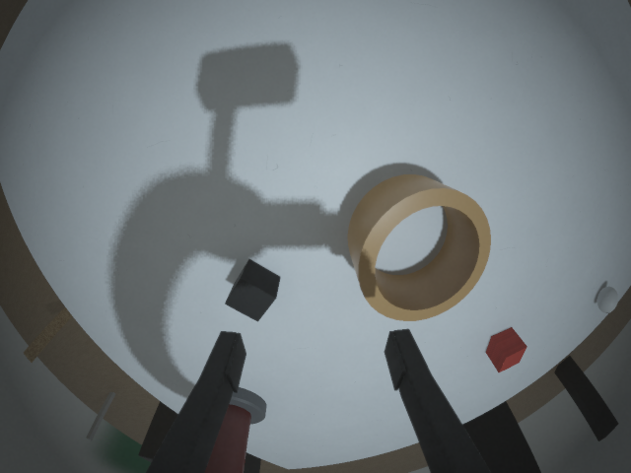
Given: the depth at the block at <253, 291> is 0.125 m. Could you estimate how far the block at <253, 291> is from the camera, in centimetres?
12.5 centimeters
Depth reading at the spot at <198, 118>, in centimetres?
11 centimeters
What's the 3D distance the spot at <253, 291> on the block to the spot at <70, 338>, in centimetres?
171.6 centimeters
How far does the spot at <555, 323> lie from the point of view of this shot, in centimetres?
18.8 centimeters
